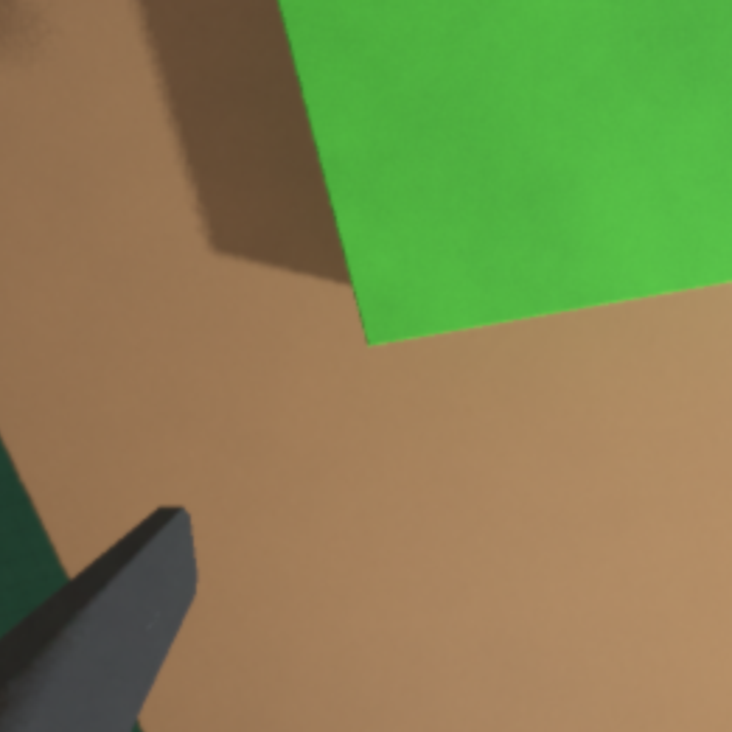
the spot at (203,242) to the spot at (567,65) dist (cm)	12
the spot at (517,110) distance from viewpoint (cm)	21
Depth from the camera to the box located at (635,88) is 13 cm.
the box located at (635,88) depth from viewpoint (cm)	13
